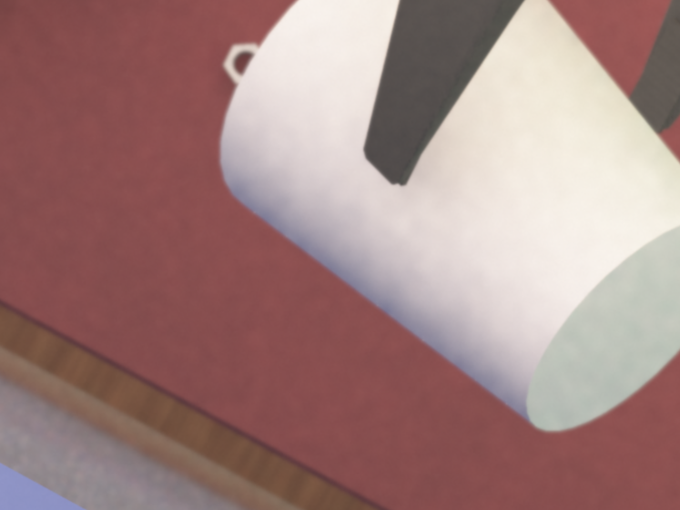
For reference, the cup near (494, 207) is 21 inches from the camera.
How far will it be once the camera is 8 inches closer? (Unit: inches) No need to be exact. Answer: That would be 13 inches.
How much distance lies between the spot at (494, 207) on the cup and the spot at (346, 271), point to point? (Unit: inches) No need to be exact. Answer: I get 2 inches.
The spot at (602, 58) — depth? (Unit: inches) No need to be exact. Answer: The depth is 33 inches.
